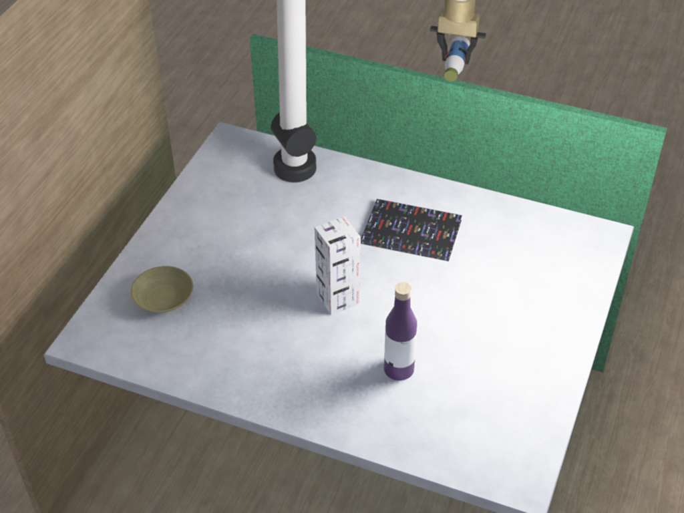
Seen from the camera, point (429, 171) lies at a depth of 2.83 metres.
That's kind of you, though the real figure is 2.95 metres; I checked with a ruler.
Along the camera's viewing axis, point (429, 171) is 2.95 metres out.
